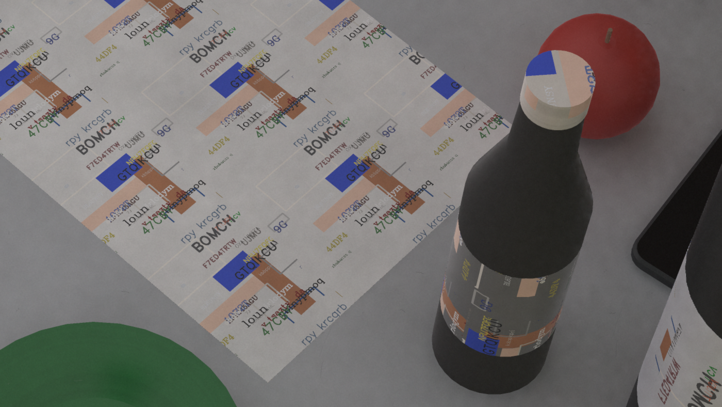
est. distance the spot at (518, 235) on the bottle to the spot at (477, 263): 3.7 cm.
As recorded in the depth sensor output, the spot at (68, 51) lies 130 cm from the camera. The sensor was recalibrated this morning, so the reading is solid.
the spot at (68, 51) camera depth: 130 cm.
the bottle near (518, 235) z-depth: 106.8 cm.
